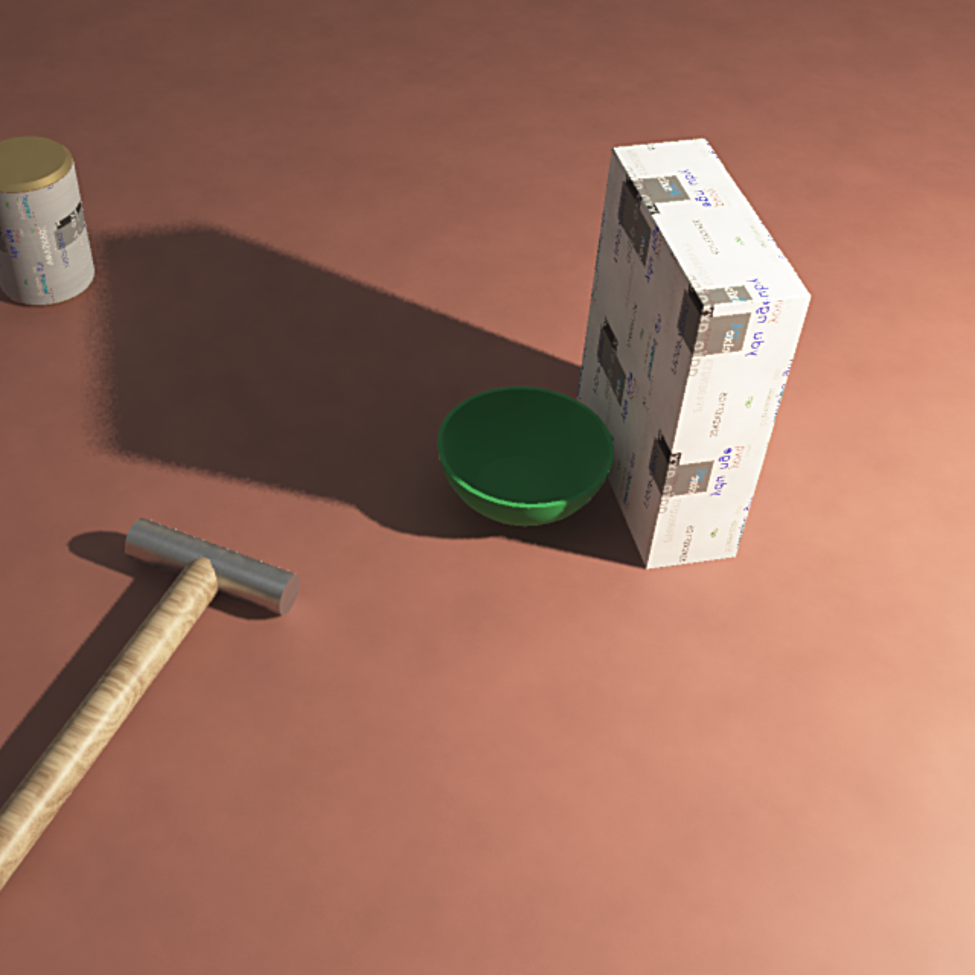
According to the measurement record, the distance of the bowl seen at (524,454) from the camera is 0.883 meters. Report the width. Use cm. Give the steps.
Distance from the camera = 88.3 cm (your figure)
Edges: (439, 456), (613, 456)
Apparent size = 613 − 439 = 174 px
Focal length ≈ 1300 px
True size = distance from the camera × apparent size / focal length = 88.3 × 174 / 1300 = 11.8 cm
